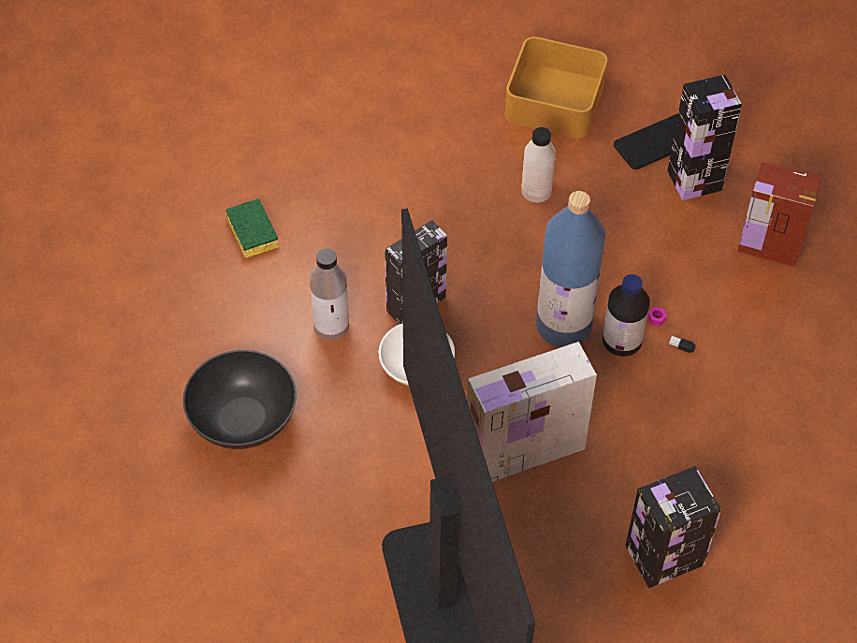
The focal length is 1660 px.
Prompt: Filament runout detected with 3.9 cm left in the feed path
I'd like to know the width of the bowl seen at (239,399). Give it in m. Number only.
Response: 0.17

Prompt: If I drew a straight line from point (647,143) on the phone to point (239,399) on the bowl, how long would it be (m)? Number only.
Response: 0.83

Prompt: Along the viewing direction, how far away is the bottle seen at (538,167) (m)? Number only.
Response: 2.68

